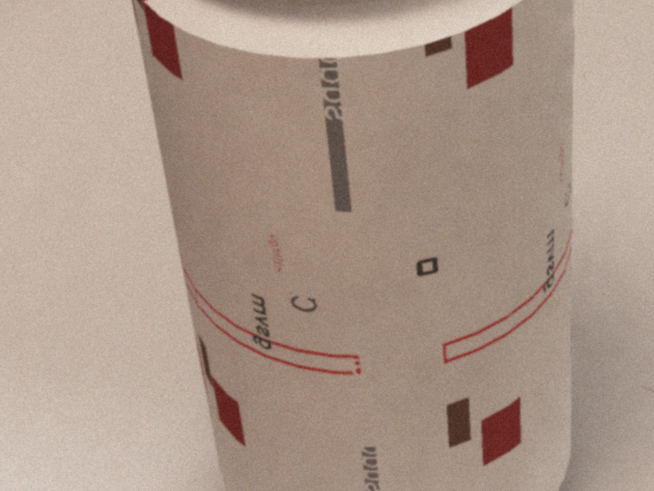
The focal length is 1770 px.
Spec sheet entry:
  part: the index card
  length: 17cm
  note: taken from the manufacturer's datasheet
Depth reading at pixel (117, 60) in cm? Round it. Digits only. 43
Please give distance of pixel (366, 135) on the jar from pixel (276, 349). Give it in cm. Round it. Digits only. 5
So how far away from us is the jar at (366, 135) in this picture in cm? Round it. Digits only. 23
